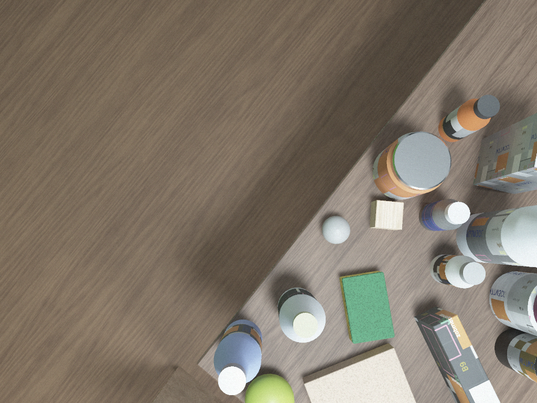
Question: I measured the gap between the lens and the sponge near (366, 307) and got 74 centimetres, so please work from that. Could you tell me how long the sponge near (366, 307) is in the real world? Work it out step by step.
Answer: Depth = 74.0 cm (from the question)
Edge pixels: (361, 273), (372, 341)
Span in the image = sqrt((372 - 361)**2 + (341 - 273)**2) = 69 px
Focal length ~ 500 px
Physical span = depth * span in the image / focal length = 74.0 * 69 / 500 = 10.2 cm
